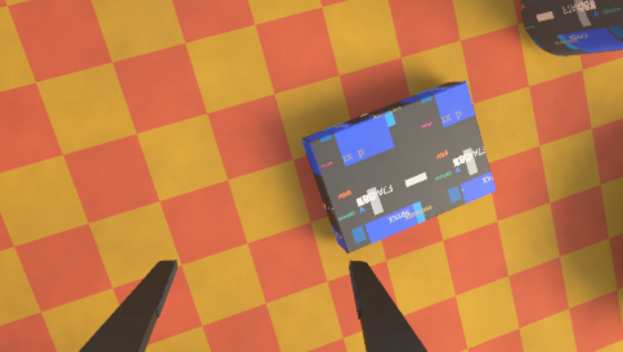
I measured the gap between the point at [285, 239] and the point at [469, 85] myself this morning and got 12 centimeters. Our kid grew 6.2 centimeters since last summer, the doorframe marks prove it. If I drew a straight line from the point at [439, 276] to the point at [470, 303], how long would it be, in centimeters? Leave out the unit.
2.5
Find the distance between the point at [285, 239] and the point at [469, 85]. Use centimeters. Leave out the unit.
12
